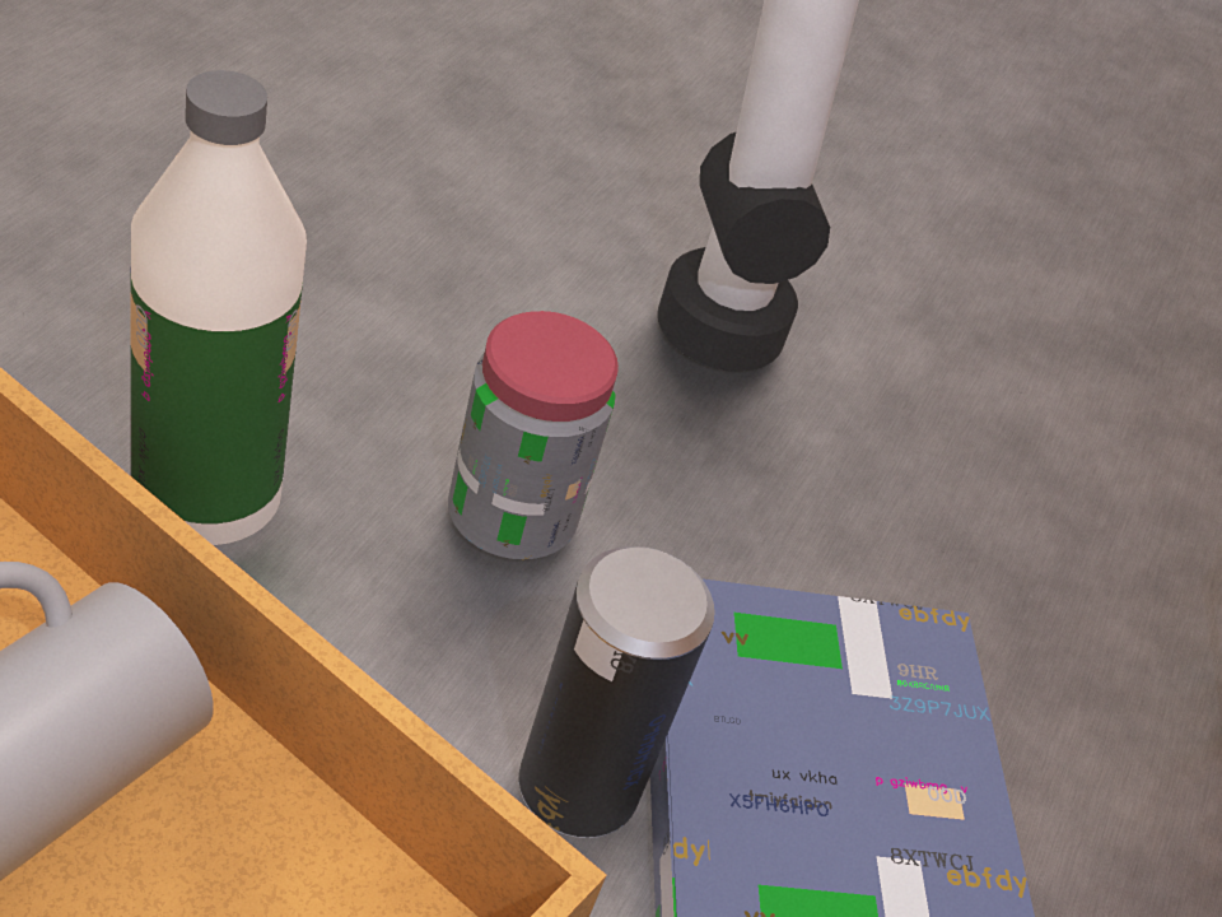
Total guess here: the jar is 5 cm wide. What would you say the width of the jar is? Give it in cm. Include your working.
Depth ≈ 72.4 cm
Opposite edges: (465, 420), (599, 449)
Apparent span = √((599 − 465)² + (449 − 420)²) = 137 px
Focal length ≈ 1600 px
True span = depth × apparent span / focal length = 72.4 × 137 / 1600 = 6.2 cm
